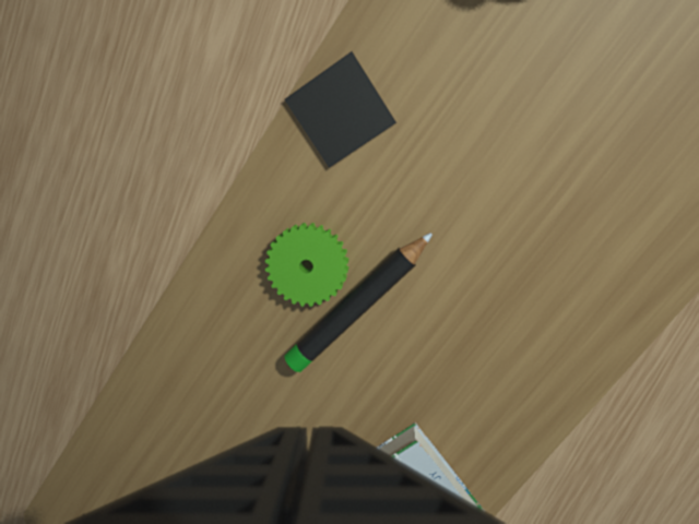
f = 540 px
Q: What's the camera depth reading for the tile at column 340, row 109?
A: About 339 mm.
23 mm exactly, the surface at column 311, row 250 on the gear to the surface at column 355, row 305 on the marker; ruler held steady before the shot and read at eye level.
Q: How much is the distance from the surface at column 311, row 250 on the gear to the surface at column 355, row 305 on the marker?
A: 23 mm.
